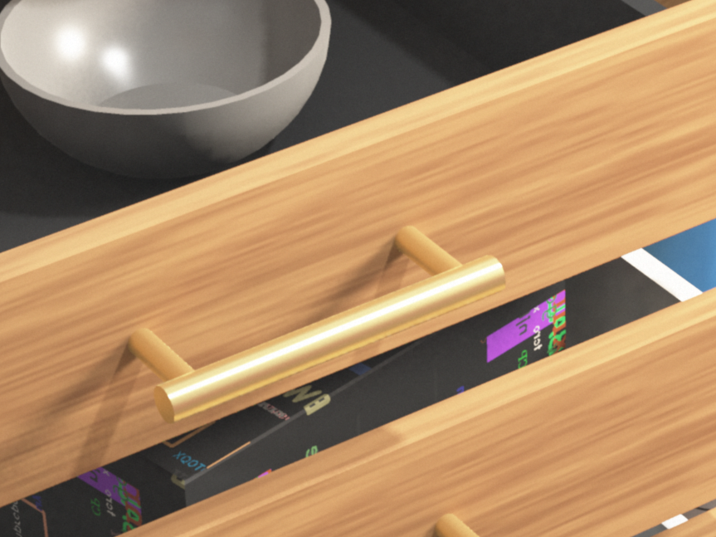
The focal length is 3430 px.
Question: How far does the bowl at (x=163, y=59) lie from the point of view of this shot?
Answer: about 1122 mm

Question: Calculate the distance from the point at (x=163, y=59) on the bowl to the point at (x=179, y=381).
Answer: about 230 mm

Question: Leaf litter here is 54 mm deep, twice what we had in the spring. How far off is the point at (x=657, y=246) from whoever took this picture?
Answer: about 1304 mm

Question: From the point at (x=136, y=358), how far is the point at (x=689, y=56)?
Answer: about 193 mm

